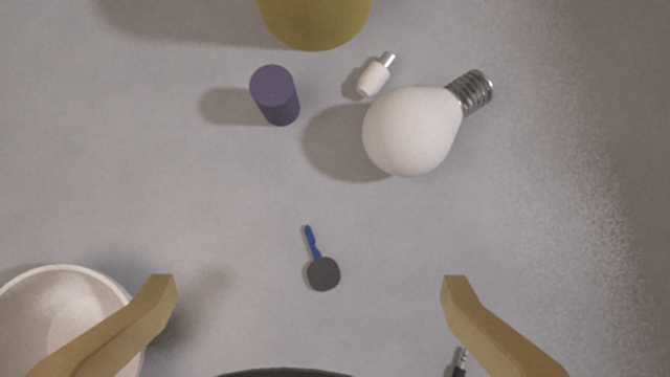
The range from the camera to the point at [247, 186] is 28.4 centimeters.
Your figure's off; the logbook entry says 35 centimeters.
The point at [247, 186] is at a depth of 35 centimeters.
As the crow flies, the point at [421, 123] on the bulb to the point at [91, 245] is 30 centimeters.
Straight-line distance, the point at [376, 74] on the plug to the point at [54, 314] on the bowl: 34.3 centimeters.
